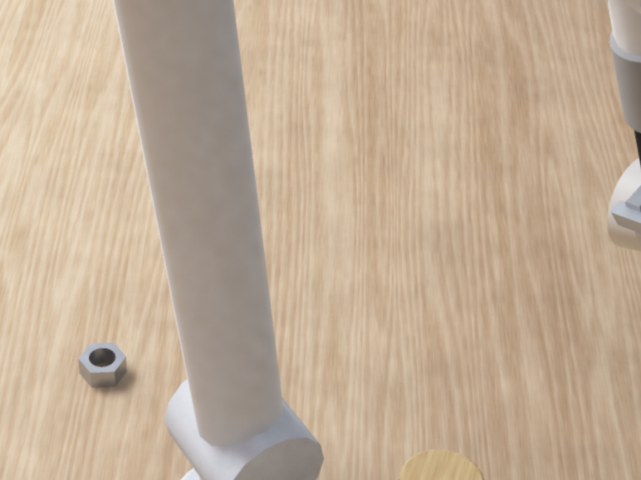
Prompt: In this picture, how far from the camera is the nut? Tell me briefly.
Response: 113.4 centimetres or so.

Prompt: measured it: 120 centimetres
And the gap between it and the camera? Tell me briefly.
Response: That's given as 120 centimetres.

